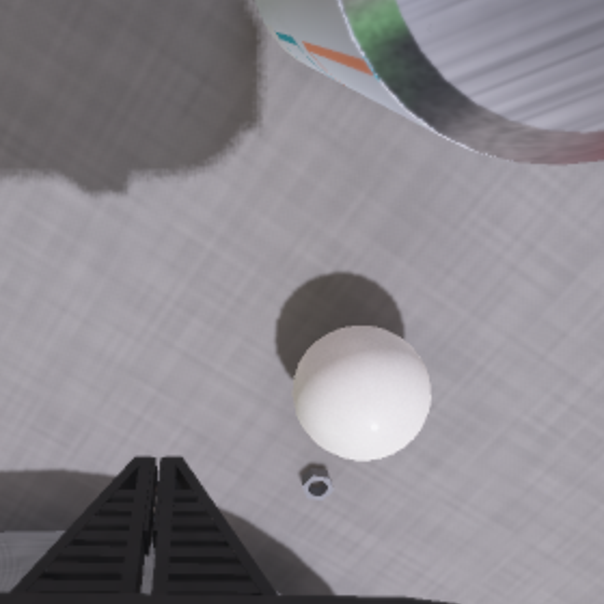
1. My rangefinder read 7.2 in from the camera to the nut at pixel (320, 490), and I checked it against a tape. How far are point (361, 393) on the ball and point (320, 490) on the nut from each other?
~1.9 in
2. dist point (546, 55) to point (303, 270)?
~4.3 in
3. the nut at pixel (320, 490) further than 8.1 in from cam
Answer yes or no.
no
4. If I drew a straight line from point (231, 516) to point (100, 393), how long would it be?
~1.9 in
